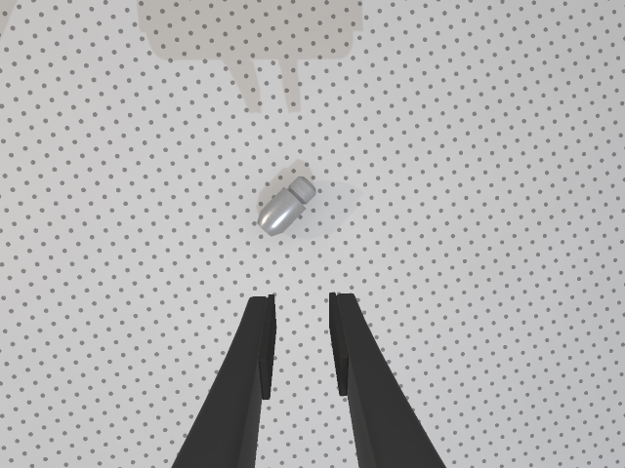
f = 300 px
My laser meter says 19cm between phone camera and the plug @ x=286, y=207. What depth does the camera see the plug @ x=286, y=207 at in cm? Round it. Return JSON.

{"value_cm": 19}

